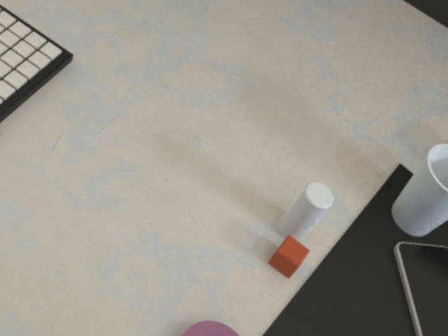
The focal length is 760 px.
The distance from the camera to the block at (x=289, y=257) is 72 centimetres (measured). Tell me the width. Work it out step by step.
Distance = 72.0 cm (your figure)
Opposite edges: (278, 248), (299, 264)
Apparent size = √((299 - 278)² + (264 - 248)²) = 26 px
Real size = distance · apparent size / focal length = 72.0 · 26 / 760 = 2.5 cm
